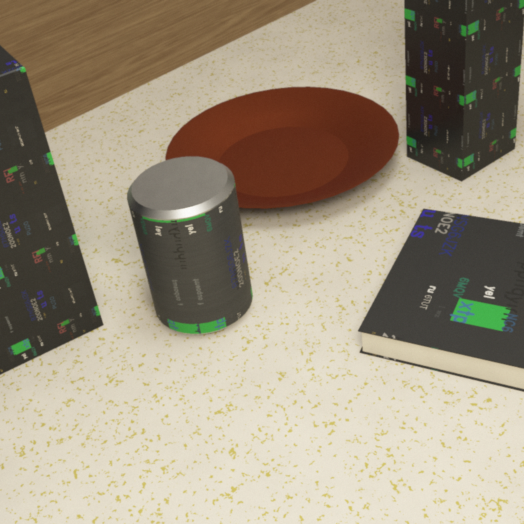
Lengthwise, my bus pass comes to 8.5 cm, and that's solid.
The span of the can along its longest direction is 12.6 cm.
